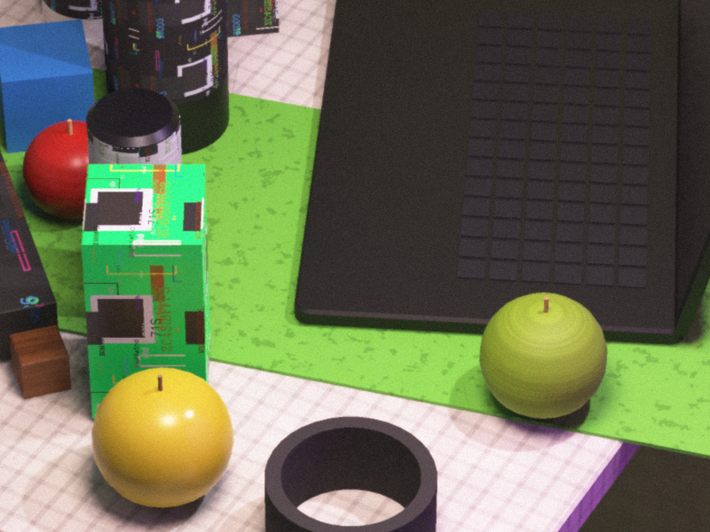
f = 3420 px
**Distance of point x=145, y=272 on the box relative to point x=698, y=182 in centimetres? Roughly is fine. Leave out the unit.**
35

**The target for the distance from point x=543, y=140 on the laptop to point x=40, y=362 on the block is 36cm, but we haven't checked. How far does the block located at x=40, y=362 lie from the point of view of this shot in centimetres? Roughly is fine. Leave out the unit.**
194

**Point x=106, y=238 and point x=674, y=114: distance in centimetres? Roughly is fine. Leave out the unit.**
44

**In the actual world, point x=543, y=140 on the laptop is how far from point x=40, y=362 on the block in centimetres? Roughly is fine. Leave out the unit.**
37

